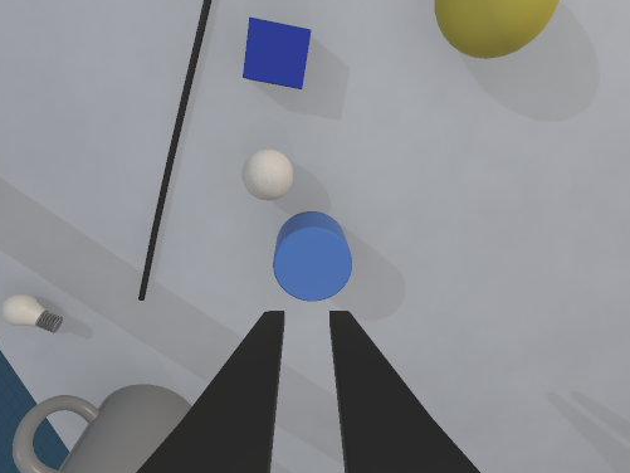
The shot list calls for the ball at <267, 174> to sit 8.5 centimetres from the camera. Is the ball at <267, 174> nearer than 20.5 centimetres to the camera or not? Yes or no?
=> no
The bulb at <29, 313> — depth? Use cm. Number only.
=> 28.3
